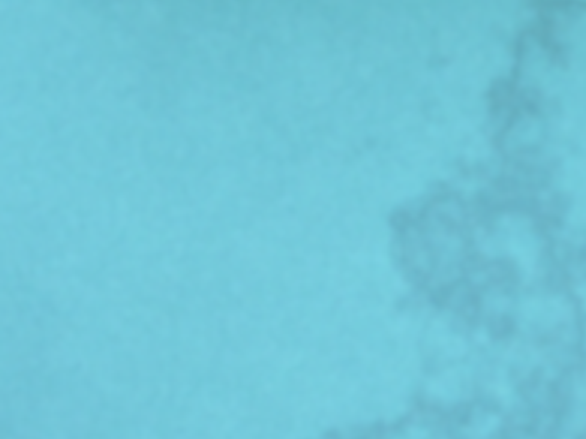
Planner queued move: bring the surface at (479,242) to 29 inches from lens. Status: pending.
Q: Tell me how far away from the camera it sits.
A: 6.3 inches
